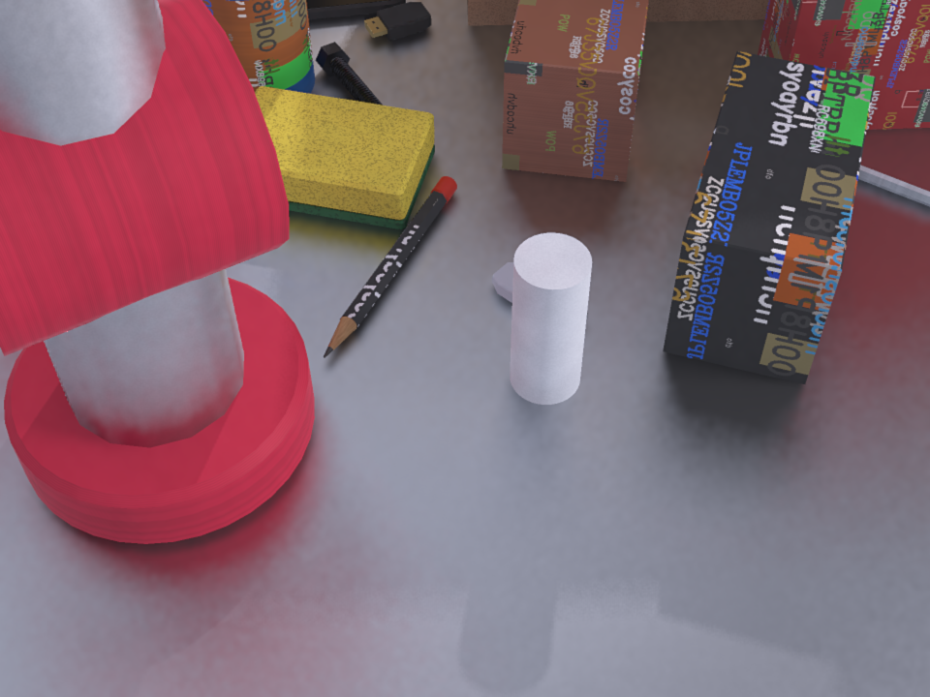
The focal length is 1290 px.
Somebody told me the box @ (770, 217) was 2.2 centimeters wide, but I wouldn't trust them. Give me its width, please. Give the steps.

Depth ≈ 55.4 cm
Edges: (694, 201), (848, 232)
Size in the image = √((848 - 694)² + (232 - 201)²) = 157 px
Actual size = depth × size in the image / focal length = 55.4 × 157 / 1290 = 6.7 cm
